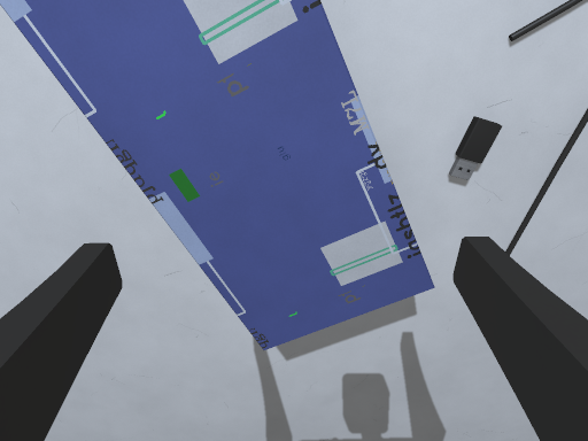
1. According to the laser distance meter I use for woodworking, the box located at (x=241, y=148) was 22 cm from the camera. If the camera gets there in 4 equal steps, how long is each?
5.5 cm
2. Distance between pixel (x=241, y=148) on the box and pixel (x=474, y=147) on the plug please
around 18.3 cm
